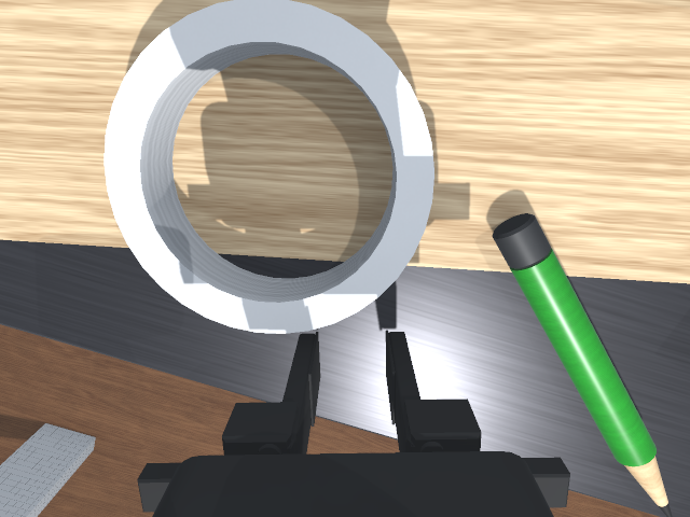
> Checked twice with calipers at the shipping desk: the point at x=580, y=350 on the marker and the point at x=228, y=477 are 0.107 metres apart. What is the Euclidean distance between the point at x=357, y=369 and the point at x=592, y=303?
0.077 metres
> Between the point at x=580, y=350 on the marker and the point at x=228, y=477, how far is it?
0.107 metres
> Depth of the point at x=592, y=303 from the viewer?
0.147 metres
